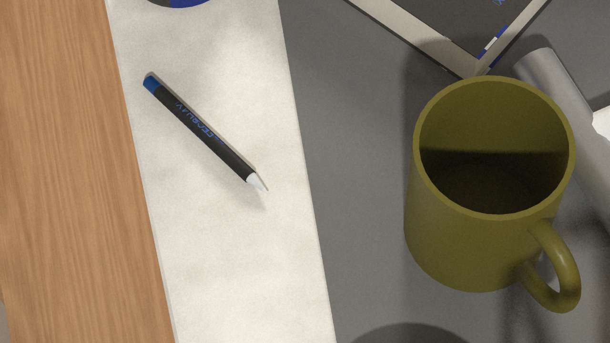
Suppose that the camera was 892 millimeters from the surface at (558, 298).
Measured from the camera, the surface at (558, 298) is 892 millimeters away.
